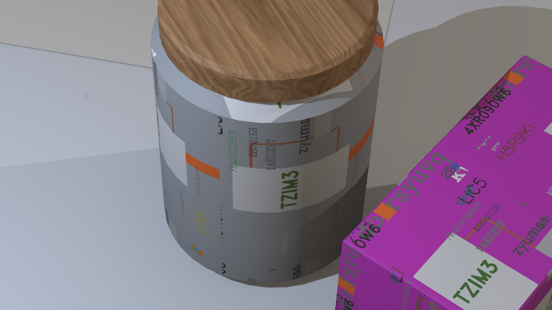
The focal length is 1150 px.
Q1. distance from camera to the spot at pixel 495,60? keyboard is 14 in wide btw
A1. 23.2 in.

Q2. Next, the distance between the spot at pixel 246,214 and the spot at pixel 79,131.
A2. 5.2 in.

